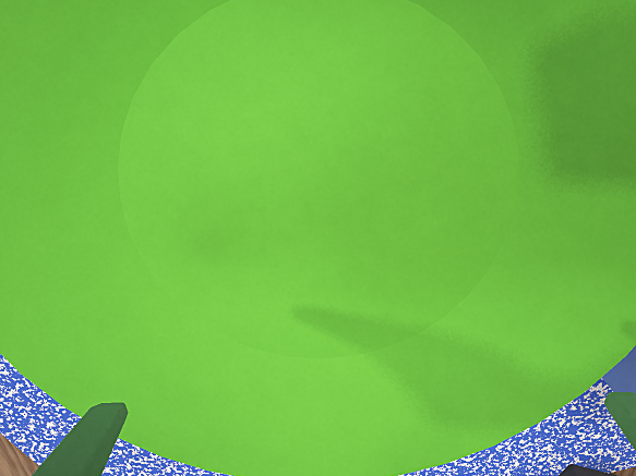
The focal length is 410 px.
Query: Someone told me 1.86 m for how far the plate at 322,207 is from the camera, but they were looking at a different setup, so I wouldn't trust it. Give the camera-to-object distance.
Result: 0.127 m
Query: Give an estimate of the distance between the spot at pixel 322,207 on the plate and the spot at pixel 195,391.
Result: 0.083 m
